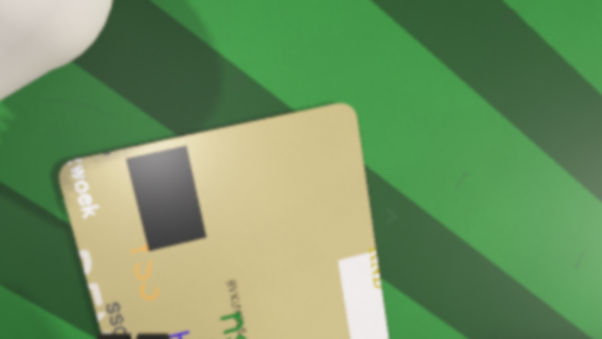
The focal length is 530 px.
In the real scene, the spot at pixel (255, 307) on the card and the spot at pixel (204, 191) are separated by 2.4 cm, point to point.
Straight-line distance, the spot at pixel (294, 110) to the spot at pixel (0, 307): 6.3 cm.
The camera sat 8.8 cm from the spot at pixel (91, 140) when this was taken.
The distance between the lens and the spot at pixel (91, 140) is 8.8 cm.
